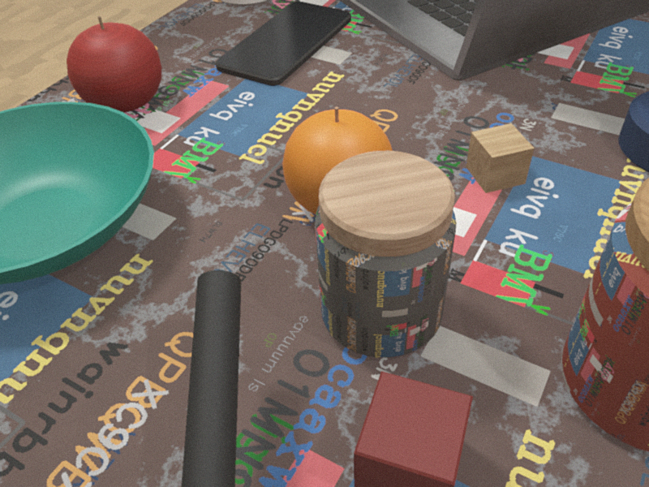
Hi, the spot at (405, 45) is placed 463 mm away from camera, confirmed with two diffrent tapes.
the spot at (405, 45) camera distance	463 mm
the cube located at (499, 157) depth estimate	326 mm
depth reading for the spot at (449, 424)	208 mm
